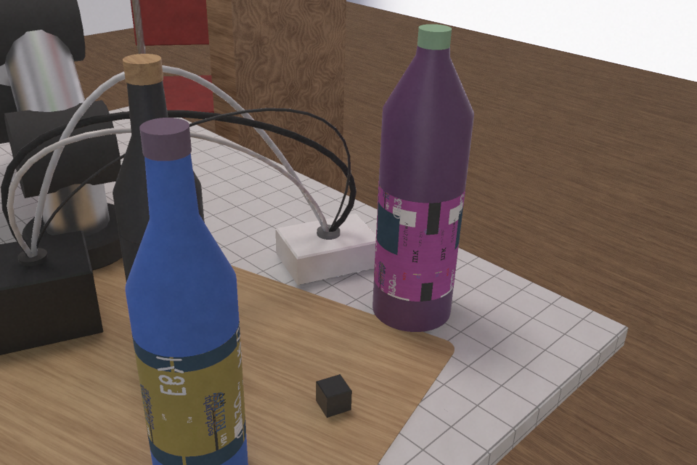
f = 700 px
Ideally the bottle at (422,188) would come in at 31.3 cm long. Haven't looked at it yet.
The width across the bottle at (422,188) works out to 8.5 cm.
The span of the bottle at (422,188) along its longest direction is 31.5 cm.
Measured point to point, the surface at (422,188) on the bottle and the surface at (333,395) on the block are 21 cm apart.
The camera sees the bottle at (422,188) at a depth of 66.8 cm.
